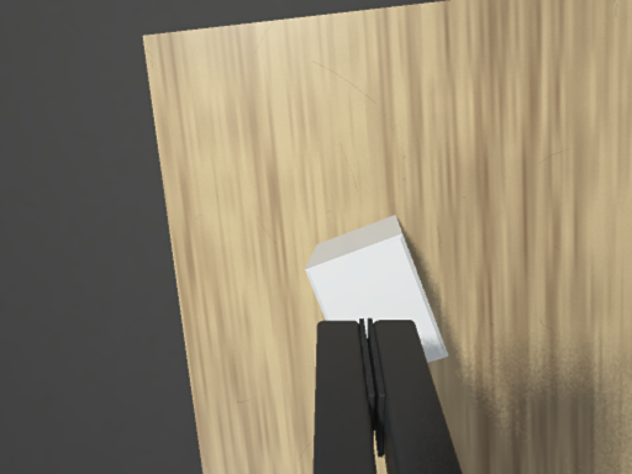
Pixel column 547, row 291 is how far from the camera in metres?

0.231 m

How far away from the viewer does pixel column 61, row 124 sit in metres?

0.239 m

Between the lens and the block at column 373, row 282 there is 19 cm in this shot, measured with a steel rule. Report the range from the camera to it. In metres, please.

0.19 m

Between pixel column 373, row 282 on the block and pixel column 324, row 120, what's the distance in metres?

0.078 m

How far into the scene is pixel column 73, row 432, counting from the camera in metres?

0.27 m

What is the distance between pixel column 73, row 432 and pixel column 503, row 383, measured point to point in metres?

0.211 m

